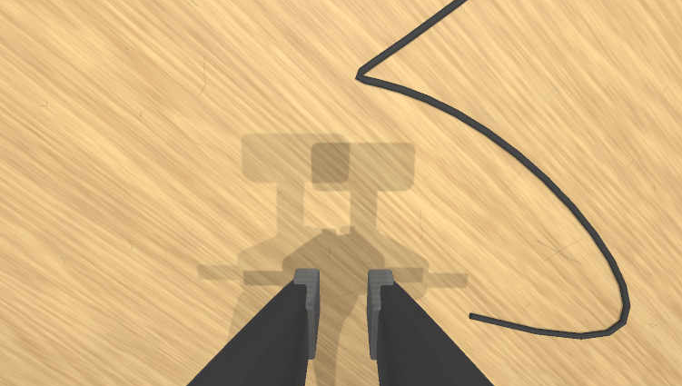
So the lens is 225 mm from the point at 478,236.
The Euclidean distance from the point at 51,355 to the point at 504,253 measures 319 mm.
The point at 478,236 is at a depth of 225 mm.
